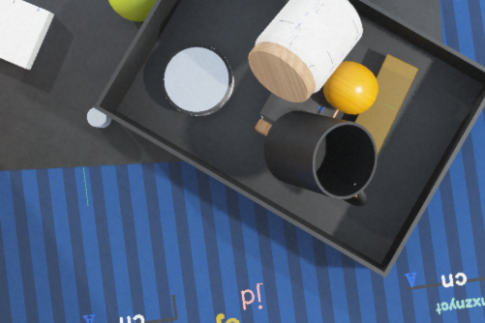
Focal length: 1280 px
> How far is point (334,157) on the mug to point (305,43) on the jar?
0.16 metres
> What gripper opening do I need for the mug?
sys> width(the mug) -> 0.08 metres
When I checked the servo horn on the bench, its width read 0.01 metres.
0.08 metres
